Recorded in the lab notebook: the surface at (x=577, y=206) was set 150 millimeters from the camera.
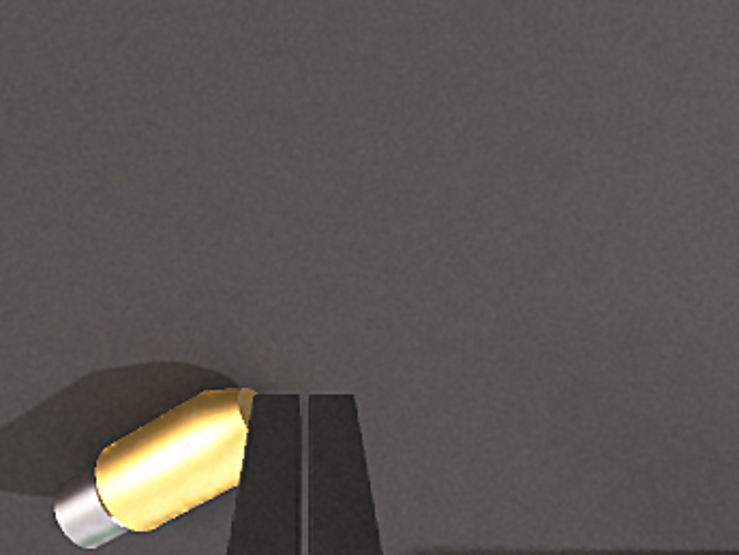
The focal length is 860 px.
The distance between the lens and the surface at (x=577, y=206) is 150 millimeters.
